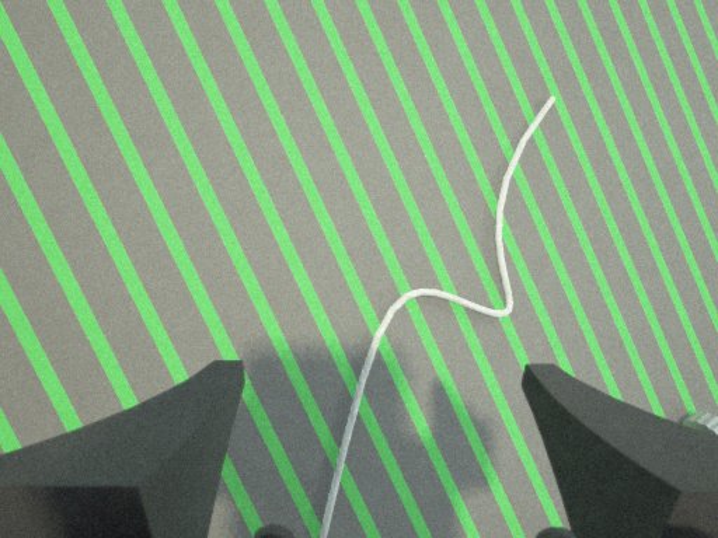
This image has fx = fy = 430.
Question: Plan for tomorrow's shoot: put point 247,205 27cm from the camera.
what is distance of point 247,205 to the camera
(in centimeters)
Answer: It's about 22.1cm away.

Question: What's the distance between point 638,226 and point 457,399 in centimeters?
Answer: Estimated: 16.9cm.

